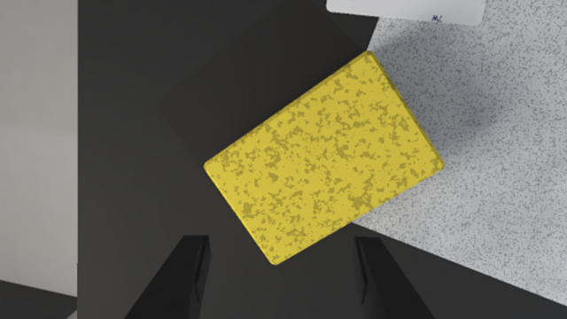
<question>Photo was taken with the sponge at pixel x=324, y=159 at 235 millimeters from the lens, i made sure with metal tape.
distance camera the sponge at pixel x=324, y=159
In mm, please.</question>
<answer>235 millimeters</answer>
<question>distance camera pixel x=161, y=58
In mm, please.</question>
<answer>about 280 millimeters</answer>
